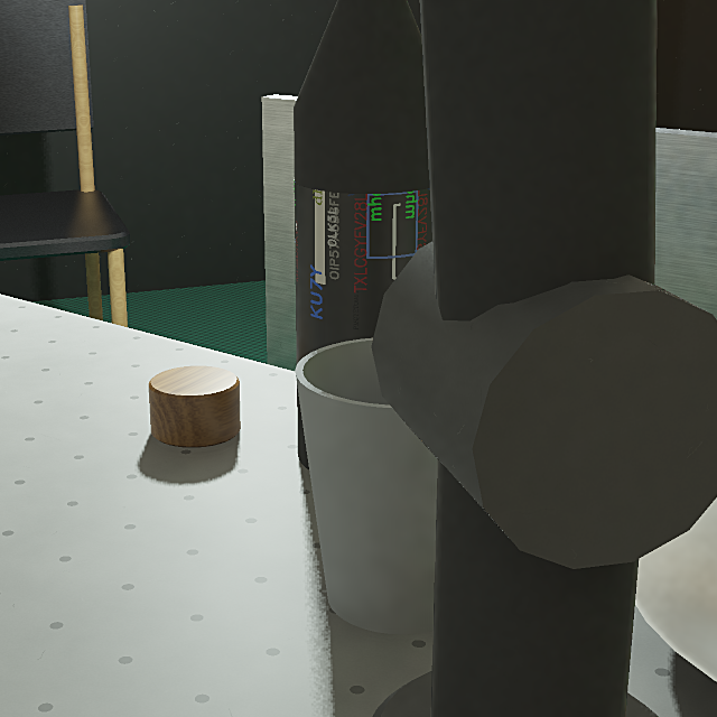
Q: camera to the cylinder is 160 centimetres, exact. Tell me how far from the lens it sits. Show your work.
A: Depth ≈ 160.0 cm, as given
No estimate is needed, so the answer is 160.0 cm.
